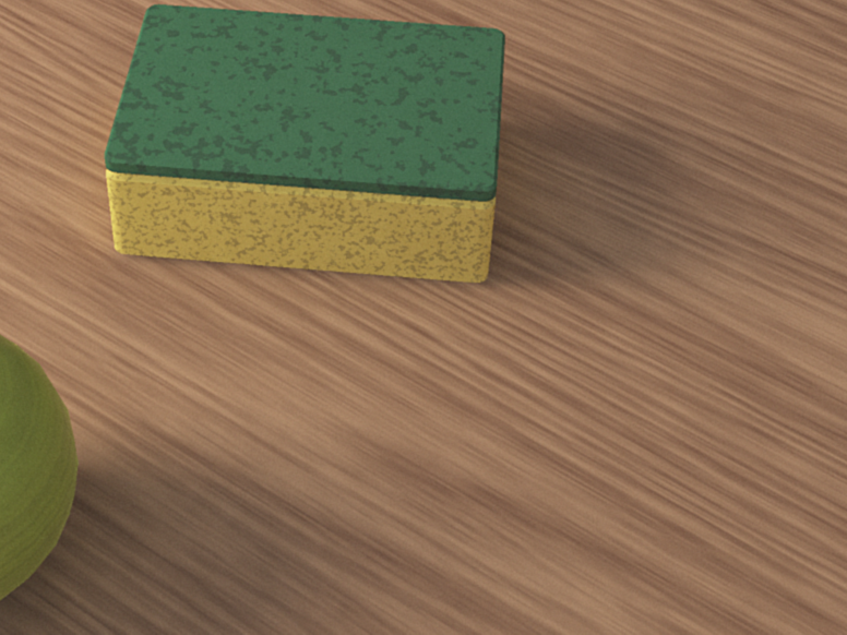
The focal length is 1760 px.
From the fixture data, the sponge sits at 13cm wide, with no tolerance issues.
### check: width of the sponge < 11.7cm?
No.

